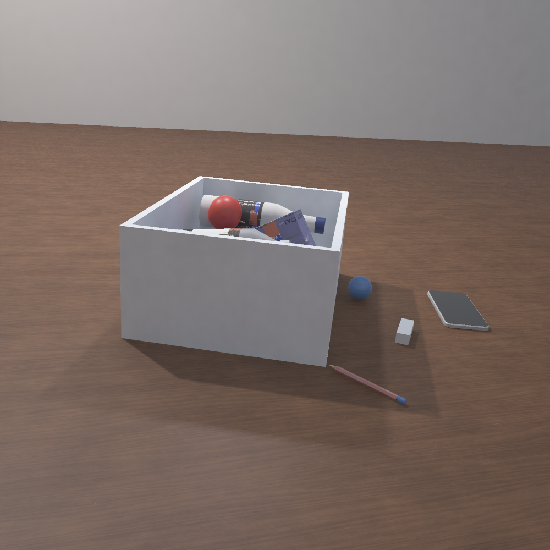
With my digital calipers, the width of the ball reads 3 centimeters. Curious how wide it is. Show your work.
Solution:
True size = 3.0 cm (as stated)
There's nothing to calculate: the width is 3.0 cm.
